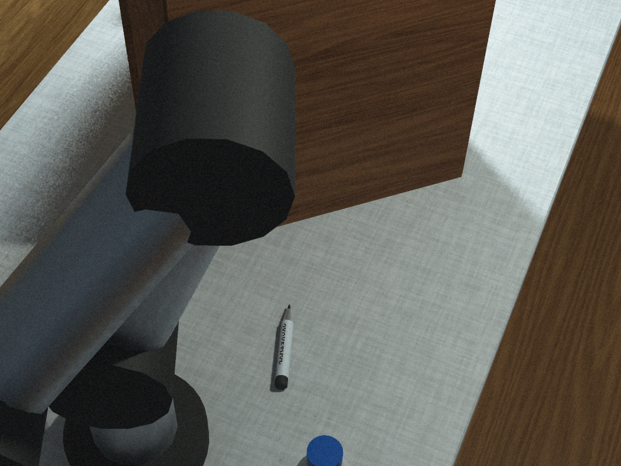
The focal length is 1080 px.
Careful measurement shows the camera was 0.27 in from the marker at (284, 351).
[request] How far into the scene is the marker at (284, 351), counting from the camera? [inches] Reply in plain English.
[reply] That 0.27 in doesn't fit this picture. I'd estimate 43.9 in.
